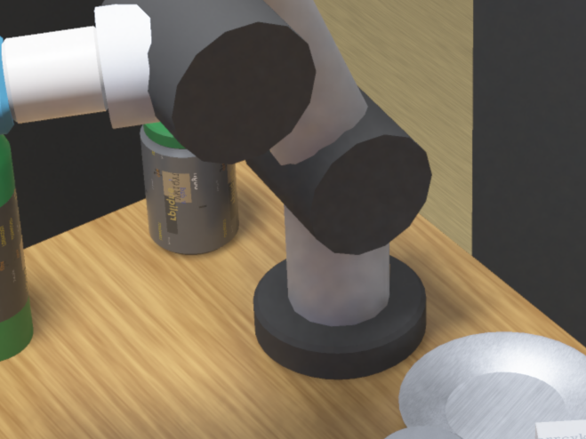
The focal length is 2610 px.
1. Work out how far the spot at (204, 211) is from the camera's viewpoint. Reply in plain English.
The camera is 2.22 m from the spot at (204, 211).
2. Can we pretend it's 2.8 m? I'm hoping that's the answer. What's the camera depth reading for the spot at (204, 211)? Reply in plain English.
About 2.22 m.
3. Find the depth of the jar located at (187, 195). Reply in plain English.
Its depth is about 2.2 m.
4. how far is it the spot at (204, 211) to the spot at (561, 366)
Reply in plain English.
About 0.34 m, straight-line.
